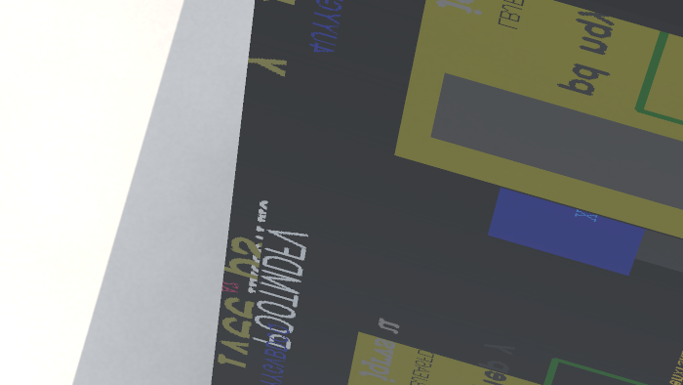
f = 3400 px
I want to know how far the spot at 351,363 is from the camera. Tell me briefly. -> 0.479m from the camera.
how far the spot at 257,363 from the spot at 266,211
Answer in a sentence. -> That's roughly 0.048m.
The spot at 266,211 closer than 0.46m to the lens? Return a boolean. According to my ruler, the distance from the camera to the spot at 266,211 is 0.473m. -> false
